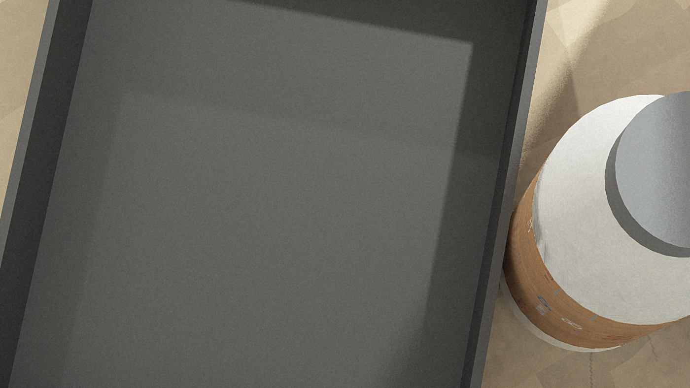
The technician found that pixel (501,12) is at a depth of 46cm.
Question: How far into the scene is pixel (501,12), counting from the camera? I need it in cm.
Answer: 46 cm

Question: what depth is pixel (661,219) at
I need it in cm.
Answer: 31.1 cm

